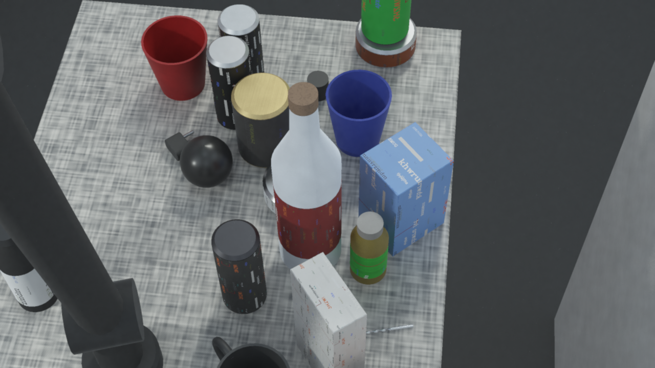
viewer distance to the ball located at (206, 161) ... 125 cm
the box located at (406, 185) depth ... 113 cm
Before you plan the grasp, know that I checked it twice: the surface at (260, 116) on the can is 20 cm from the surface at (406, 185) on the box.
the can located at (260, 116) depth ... 117 cm
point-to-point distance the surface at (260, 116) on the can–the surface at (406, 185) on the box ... 20 cm
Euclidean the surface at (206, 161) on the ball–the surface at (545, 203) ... 120 cm
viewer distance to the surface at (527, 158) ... 229 cm
